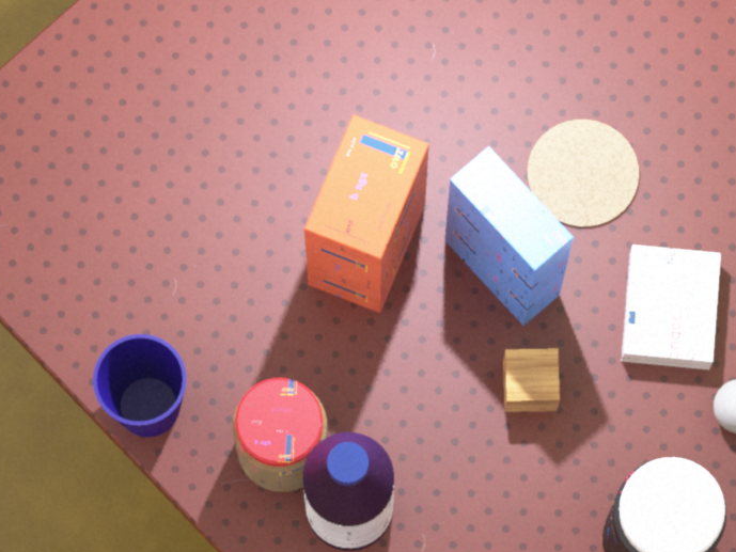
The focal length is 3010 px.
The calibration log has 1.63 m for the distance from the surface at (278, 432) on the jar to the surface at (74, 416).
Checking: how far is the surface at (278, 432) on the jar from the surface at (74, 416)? 1.63 m.
